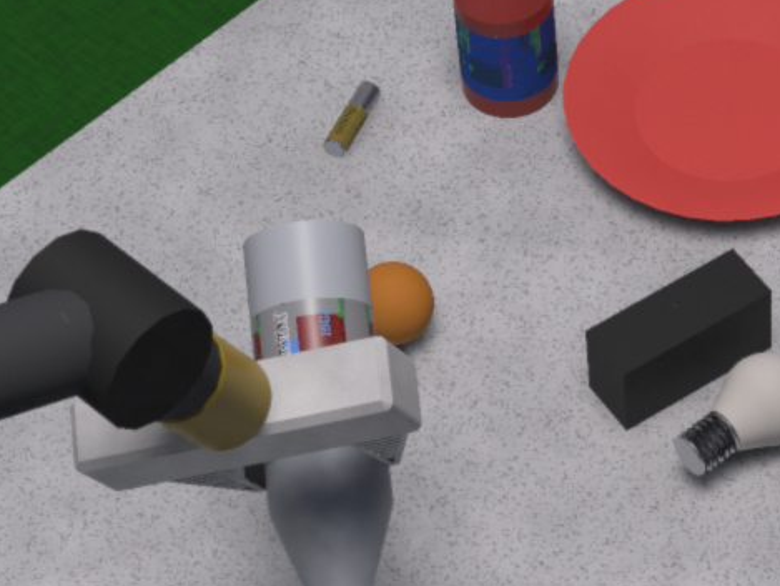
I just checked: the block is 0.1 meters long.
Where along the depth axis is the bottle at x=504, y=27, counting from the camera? around 1.77 meters
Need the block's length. 0.1 meters
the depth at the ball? around 1.7 meters
